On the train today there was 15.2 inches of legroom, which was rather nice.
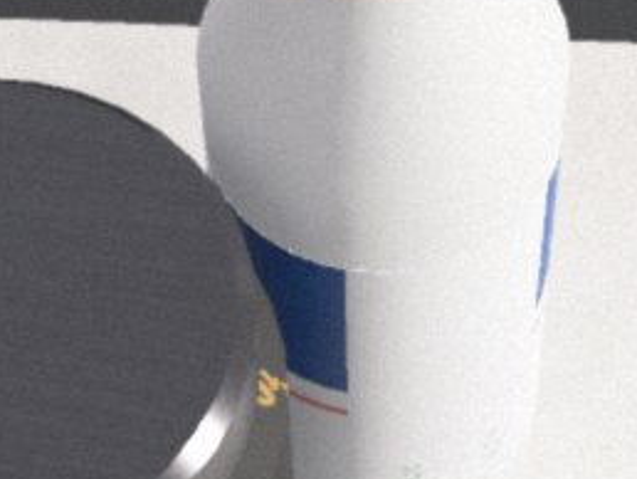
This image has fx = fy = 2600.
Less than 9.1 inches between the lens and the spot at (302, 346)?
no
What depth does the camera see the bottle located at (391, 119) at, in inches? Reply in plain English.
It's roughly 11.3 inches from the lens.
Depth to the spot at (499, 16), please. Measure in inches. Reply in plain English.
11.2 inches.
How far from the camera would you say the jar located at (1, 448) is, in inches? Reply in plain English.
It's roughly 10.7 inches from the lens.
